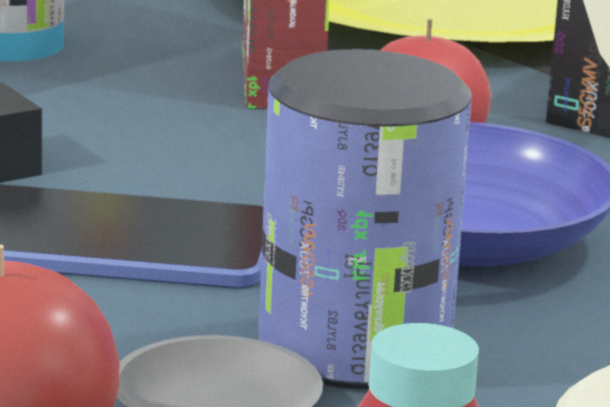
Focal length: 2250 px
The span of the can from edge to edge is 7 cm.
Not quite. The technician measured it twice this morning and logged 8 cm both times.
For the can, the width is 8 cm.
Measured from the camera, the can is 88 cm away.
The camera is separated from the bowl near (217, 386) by 90 cm.
